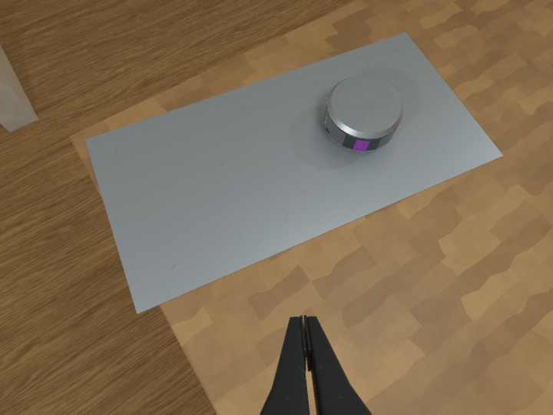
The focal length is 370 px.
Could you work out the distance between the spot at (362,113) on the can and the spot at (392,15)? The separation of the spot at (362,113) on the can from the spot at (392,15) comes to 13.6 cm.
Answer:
13.6 cm
